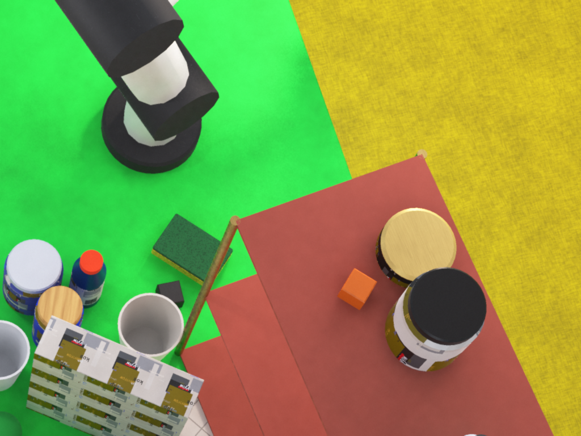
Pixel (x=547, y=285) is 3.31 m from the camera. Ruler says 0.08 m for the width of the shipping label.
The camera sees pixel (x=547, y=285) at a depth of 3.31 m.
